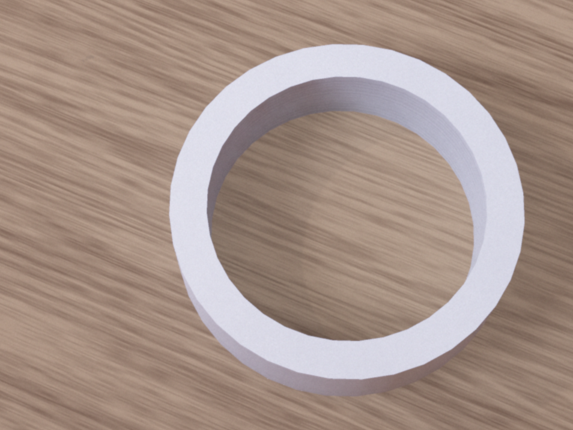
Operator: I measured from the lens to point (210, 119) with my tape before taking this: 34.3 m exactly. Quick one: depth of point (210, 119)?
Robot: Roughly 34.3 centimeters. The 34.3 m figure must have the wrong number or unit.
